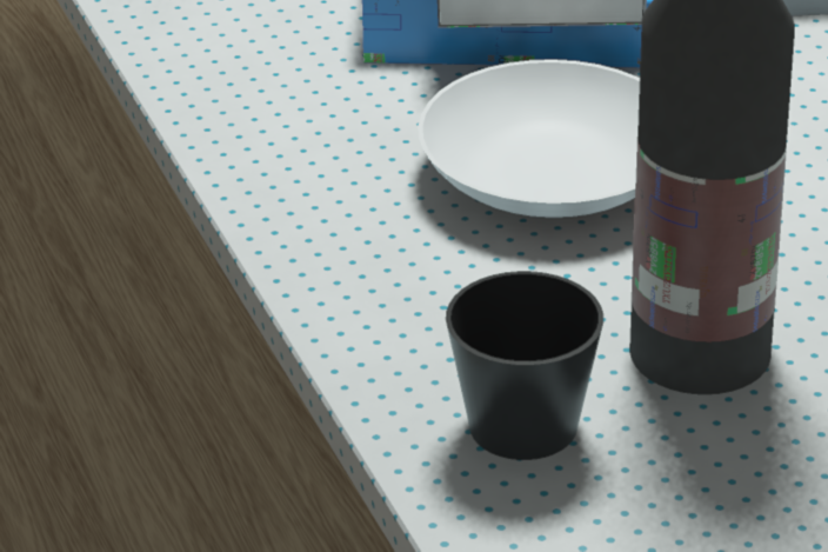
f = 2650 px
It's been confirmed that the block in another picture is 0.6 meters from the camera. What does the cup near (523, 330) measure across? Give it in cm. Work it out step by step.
Depth: about 151.7 cm
Edge pixels: (459, 379), (596, 348)
Size in pixels = sqrt((596 - 459)^2 + (379 - 348)^2) = 140 px
True size = depth * size in pixels / focal length = 151.7 * 140 / 2650 = 8.0 cm
